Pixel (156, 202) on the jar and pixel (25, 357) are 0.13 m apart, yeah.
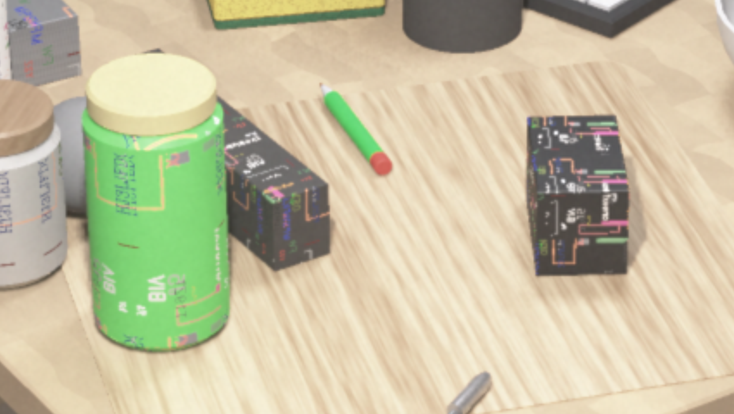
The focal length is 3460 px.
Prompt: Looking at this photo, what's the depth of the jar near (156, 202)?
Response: 1.92 m

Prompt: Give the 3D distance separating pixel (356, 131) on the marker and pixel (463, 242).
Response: 0.14 m

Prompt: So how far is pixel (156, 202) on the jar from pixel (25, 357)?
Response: 0.13 m

